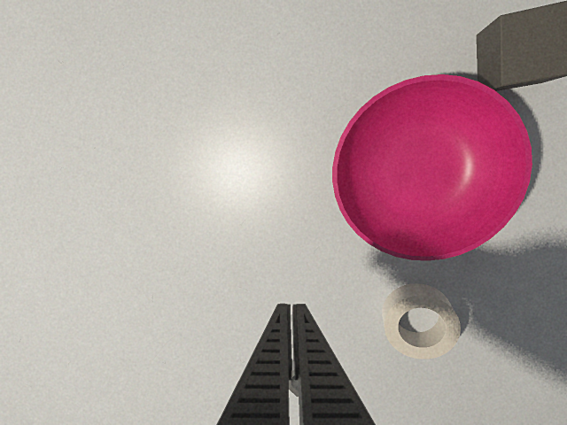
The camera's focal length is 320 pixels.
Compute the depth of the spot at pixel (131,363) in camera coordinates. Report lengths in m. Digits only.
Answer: 0.321
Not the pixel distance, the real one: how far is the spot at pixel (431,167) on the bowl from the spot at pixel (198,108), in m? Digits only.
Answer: 0.177
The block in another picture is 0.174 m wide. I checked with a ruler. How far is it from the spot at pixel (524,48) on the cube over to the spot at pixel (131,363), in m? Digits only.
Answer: 0.398
